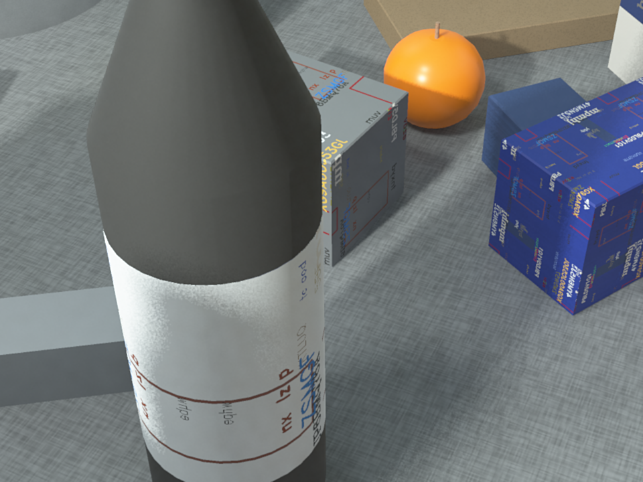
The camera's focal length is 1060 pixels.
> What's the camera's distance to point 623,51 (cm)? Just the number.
69
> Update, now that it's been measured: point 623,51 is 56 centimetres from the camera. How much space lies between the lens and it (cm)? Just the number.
56
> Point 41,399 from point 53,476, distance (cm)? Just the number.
4
